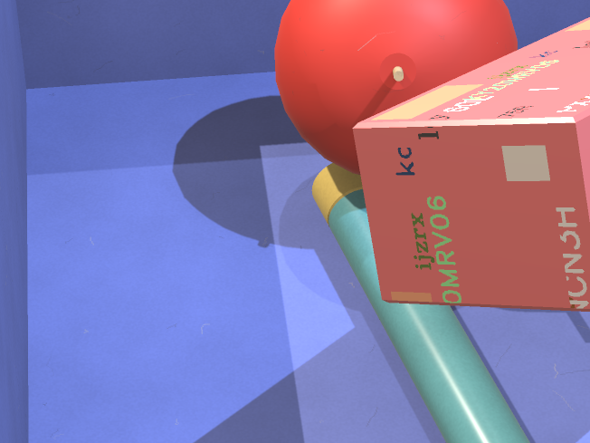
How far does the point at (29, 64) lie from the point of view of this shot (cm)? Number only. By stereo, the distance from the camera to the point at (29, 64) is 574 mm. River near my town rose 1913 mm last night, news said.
57.4
